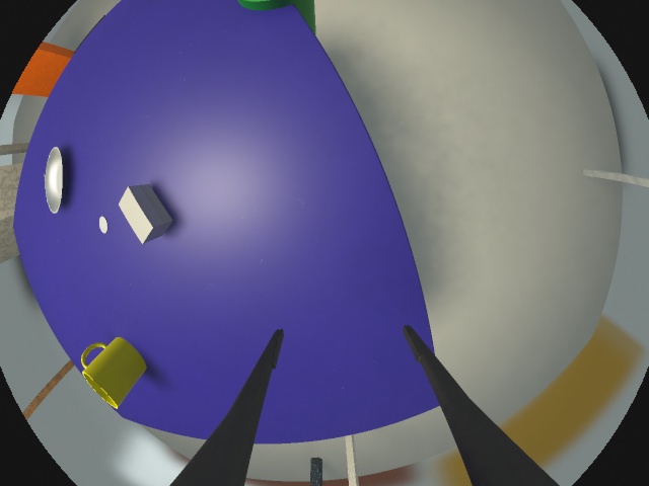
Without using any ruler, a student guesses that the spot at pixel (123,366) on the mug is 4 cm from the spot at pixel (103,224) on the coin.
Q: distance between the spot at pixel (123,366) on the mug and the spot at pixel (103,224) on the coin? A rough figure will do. 24 cm
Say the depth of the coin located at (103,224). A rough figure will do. 19 cm
